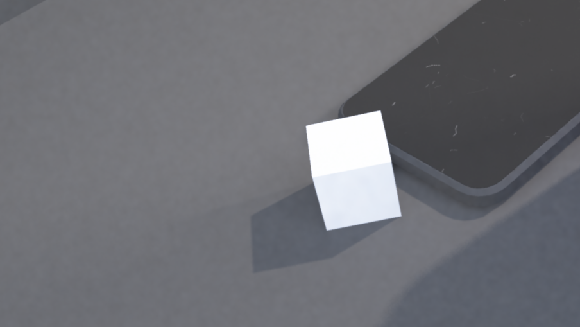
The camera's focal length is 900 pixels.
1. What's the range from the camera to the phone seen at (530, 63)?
Roughly 12.8 in
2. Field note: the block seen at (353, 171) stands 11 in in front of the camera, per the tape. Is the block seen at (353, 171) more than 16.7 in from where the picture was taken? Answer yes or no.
No
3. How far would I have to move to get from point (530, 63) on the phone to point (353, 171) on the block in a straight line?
Roughly 3.5 in
